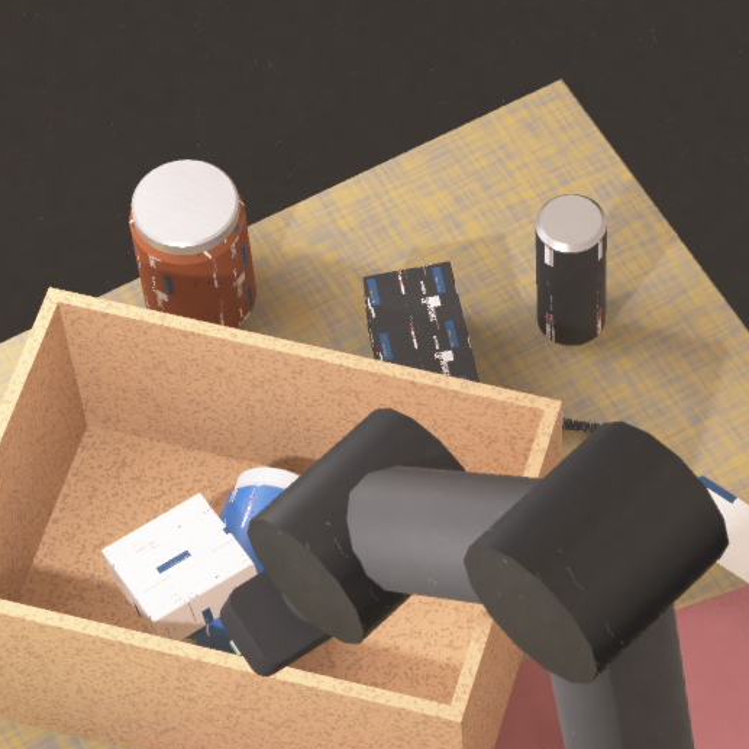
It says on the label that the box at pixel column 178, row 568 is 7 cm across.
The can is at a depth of 206 cm.
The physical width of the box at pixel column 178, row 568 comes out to 7 cm.
